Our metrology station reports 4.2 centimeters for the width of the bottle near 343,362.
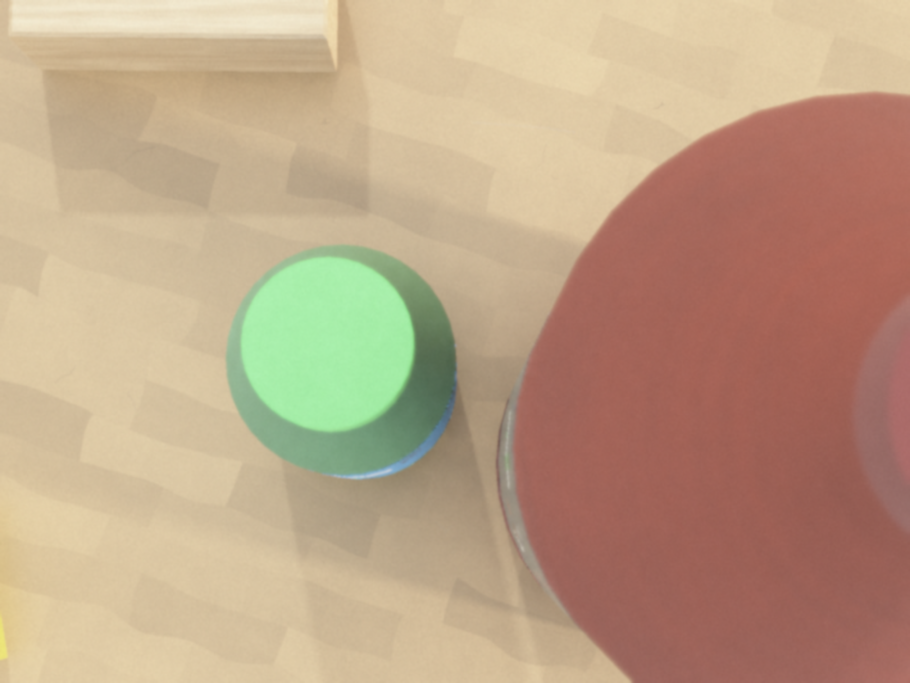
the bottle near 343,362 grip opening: 4.2 centimeters
